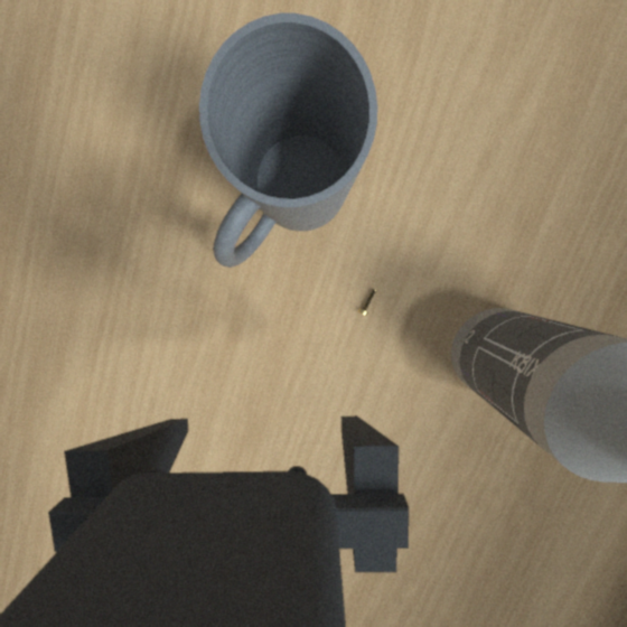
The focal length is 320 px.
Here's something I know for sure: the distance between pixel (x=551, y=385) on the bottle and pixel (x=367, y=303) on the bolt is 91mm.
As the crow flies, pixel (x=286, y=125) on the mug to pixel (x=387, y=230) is 73mm.
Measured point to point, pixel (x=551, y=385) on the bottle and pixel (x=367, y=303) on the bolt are 91mm apart.
